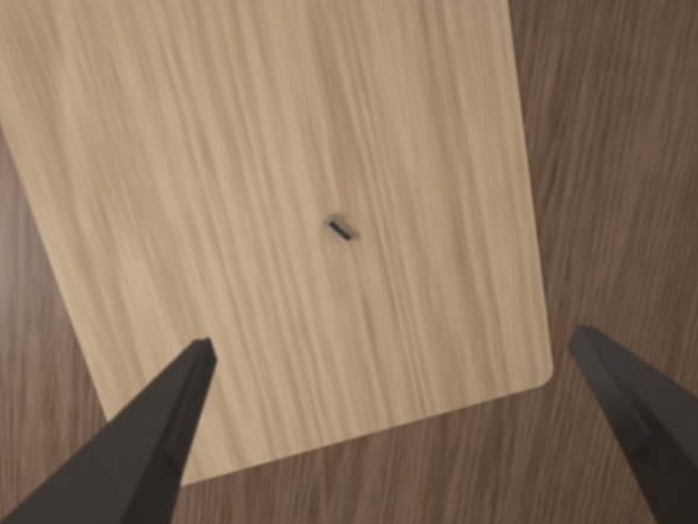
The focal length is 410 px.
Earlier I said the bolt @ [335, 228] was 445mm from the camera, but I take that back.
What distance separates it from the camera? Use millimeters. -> 350mm.
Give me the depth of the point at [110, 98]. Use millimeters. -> 321mm.
